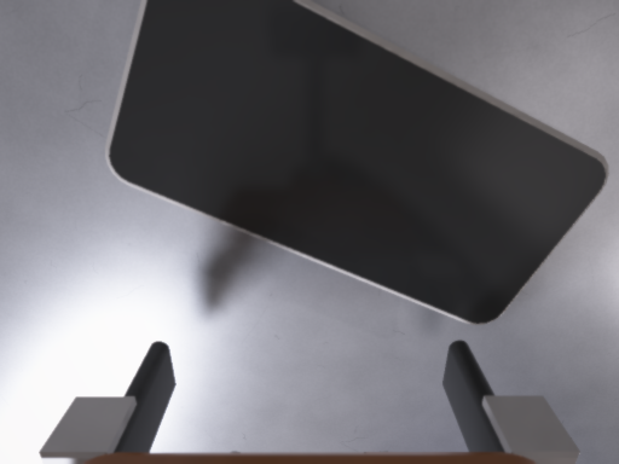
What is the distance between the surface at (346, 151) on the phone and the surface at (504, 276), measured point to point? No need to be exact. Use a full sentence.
The direct distance between the surface at (346, 151) on the phone and the surface at (504, 276) works out to 7 cm.
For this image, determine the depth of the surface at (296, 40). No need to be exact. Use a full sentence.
The surface at (296, 40) is at a depth of 11 cm.
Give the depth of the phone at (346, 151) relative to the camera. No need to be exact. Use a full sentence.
The distance between the lens and the phone at (346, 151) is 12 cm.
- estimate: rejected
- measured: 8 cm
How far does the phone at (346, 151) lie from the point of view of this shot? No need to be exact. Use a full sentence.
The phone at (346, 151) has a depth from the camera of 8 cm.
